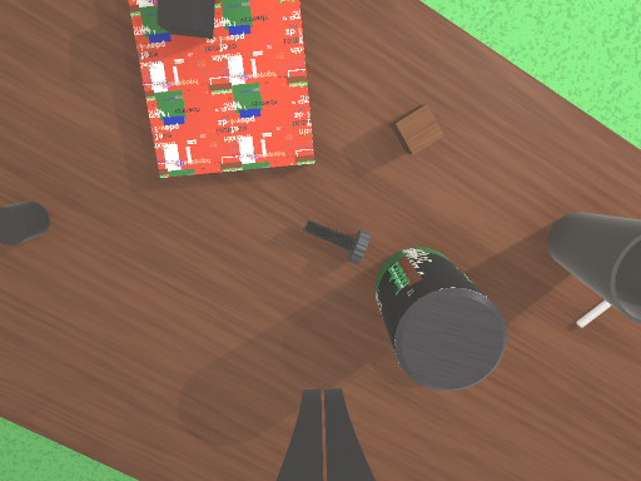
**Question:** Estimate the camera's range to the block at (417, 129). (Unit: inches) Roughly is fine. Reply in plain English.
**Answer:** Depth: 13 inches.

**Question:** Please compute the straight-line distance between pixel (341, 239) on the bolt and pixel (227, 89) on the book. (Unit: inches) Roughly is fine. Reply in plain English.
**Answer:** Straight line: 6 inches.

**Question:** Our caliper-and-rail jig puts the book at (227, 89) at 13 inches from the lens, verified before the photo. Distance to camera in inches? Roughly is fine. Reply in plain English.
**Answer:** 13 inches from the camera.

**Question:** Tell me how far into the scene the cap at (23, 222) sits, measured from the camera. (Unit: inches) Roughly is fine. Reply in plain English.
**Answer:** The depth is 13 inches.

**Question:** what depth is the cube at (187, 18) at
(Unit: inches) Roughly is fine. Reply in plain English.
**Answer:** It's 11 inches away.

